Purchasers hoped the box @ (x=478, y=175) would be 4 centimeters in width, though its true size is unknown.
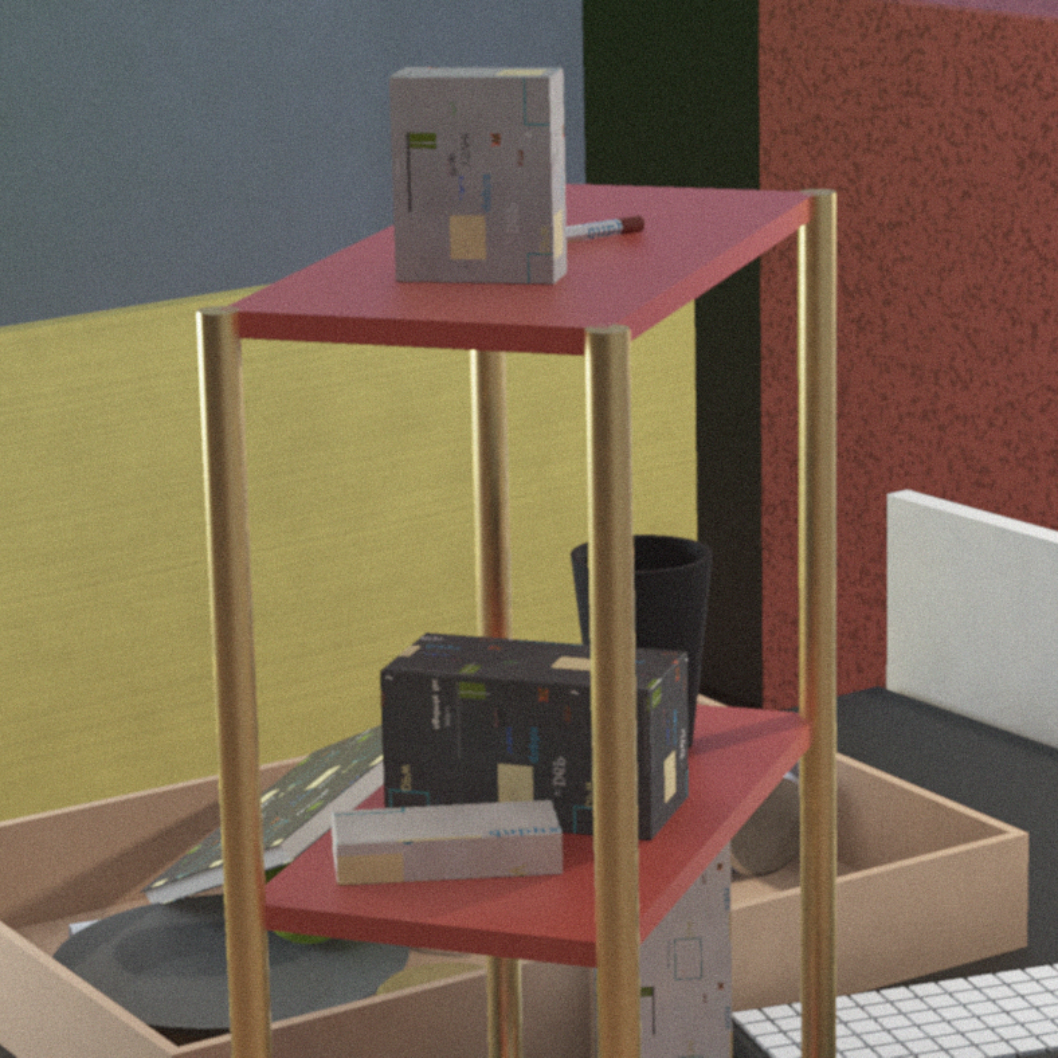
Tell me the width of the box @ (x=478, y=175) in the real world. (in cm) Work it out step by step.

Depth ≈ 155.5 cm
Opposite edges: (392, 177), (564, 174)
Apparent span = √((564 - 392)² + (177 - 174)²) = 172 px
Focal length ≈ 3610 px
Actual span = depth × apparent span / focal length = 155.5 × 172 / 3610 = 7.4 cm
